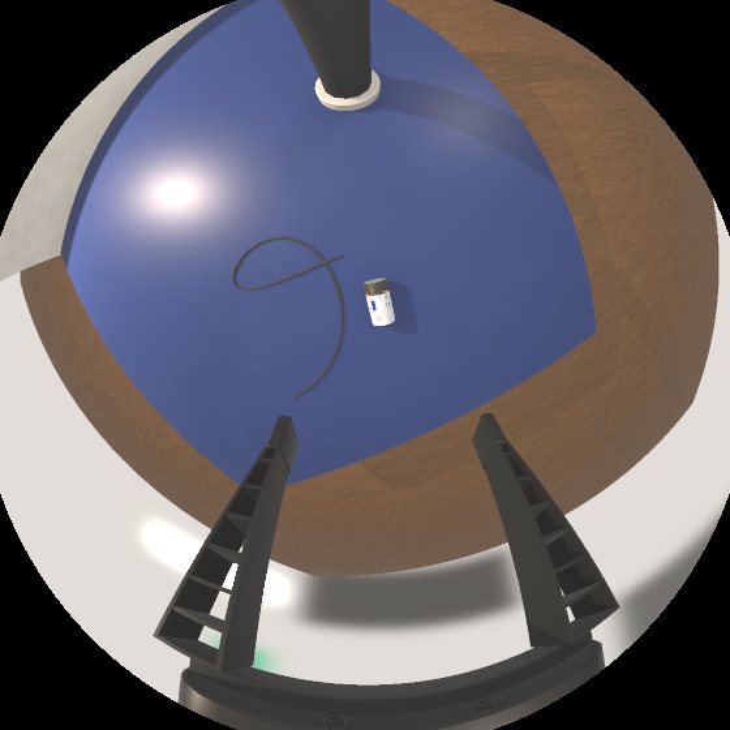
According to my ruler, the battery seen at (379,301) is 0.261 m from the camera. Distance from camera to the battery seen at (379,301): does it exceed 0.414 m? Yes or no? No.
